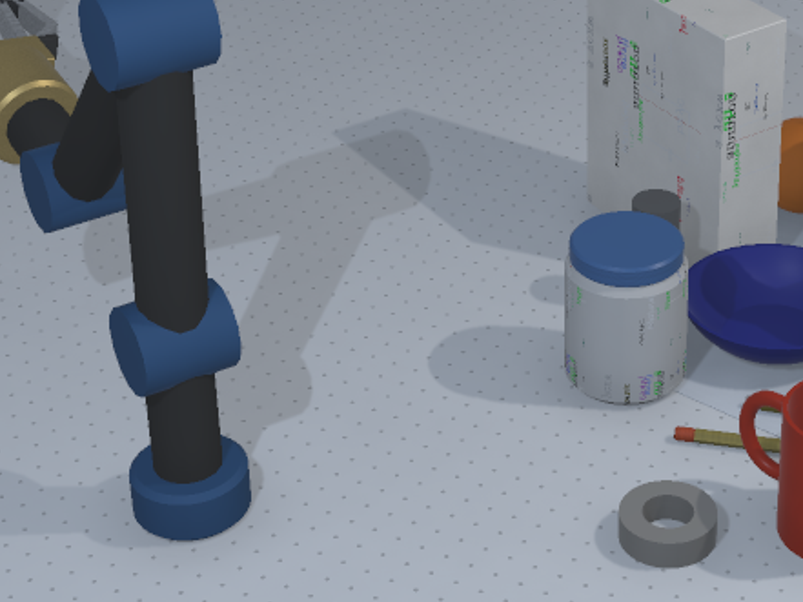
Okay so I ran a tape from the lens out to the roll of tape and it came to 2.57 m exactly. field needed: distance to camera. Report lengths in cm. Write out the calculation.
Distance = 257.0 cm, as given
There's nothing to calculate: the depth is 257.0 cm.
